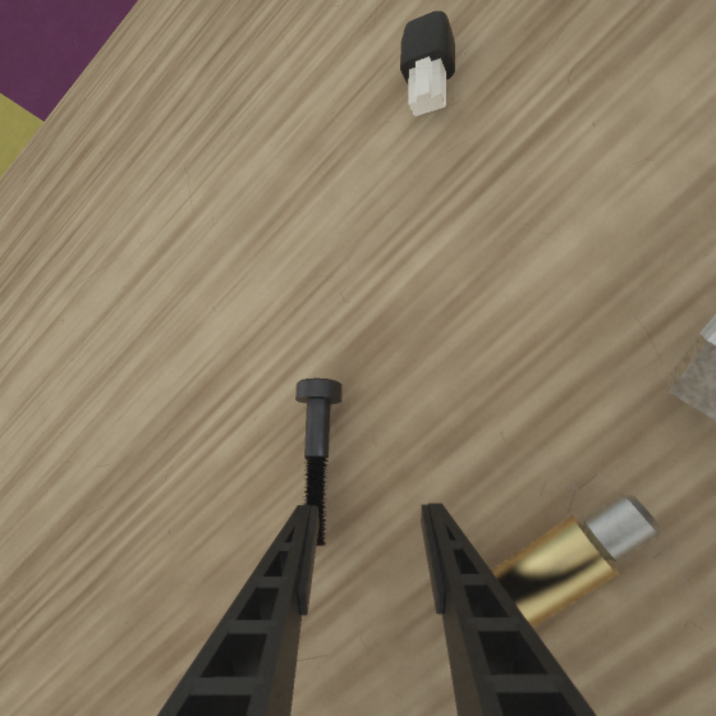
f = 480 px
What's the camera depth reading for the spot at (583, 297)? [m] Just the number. 0.135
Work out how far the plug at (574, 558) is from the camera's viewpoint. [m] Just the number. 0.108
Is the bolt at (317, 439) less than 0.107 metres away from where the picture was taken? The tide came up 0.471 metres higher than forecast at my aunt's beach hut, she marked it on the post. no
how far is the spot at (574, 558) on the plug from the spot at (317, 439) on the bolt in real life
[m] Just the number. 0.077
